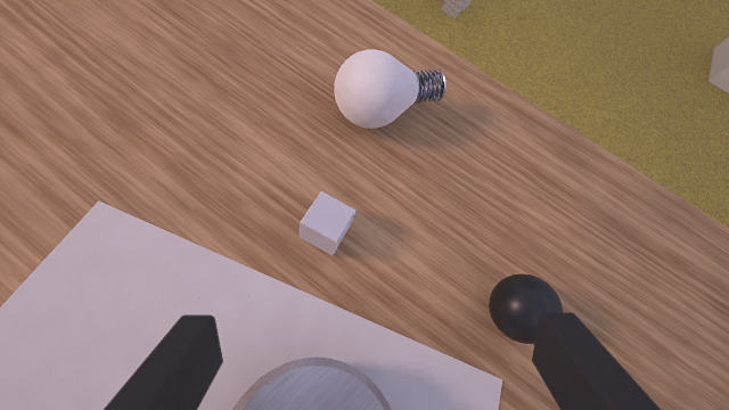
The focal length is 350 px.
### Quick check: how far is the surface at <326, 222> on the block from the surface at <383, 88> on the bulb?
4.1 in or so.

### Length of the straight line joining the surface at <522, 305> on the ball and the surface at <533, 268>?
Roughly 2.7 in.

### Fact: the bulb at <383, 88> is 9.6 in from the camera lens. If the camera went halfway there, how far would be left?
That comes to 4.8 in.

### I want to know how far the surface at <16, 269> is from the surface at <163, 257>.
I get 2.9 in.

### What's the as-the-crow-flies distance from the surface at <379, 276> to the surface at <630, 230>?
Straight line: 9 in.

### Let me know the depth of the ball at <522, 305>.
Depth: 8 in.

